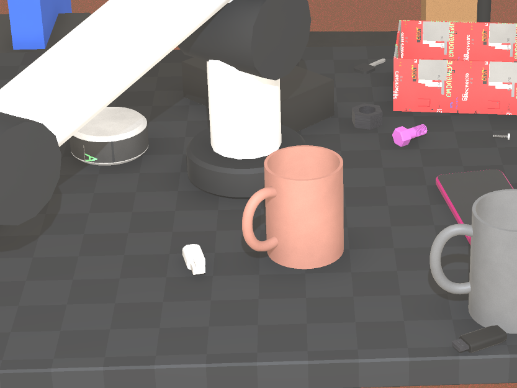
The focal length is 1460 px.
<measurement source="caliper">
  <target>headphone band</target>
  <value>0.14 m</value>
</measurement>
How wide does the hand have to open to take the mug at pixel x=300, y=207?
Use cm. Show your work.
Depth ≈ 136.8 cm
Endpoints: (245, 207), (343, 207)
Apparent size = 343 - 245 = 98 px
True size = depth · apparent size / focal length = 136.8 · 98 / 1460 = 9.2 cm
